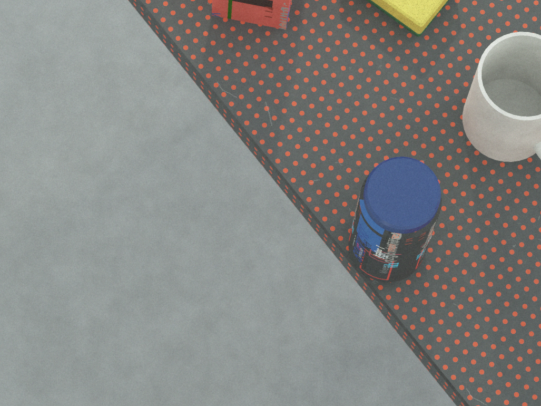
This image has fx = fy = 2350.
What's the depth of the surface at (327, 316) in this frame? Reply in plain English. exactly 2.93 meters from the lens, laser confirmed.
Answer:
It's 2.93 meters.
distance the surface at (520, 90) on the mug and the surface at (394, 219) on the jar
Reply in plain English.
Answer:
It comes to 0.25 meters.
